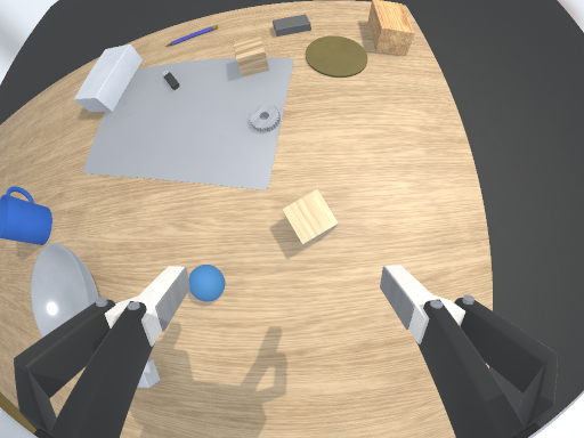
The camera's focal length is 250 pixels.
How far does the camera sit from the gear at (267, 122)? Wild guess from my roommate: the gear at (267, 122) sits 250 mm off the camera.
291 mm
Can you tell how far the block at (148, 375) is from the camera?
235 mm
